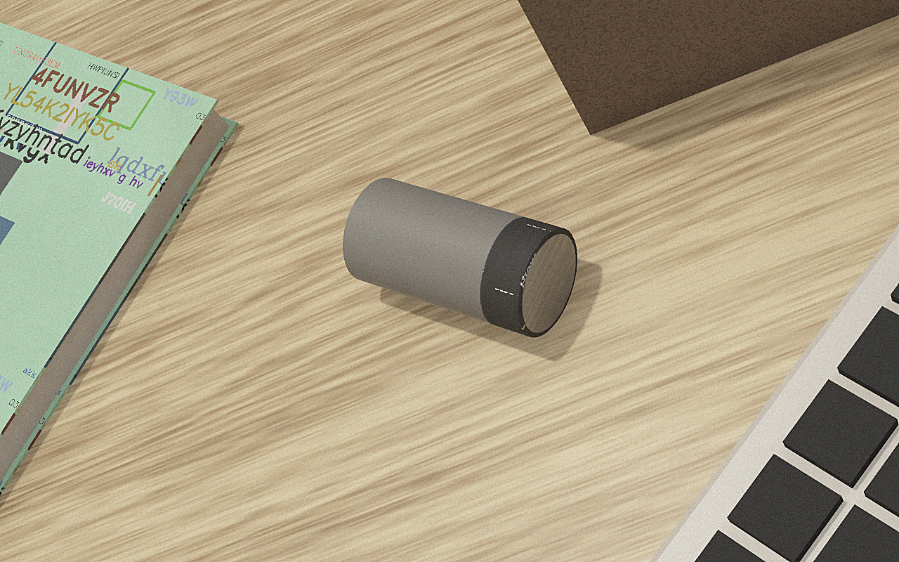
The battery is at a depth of 339 millimeters.
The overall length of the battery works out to 55 millimeters.
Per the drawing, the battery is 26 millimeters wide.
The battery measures 26 millimeters across.
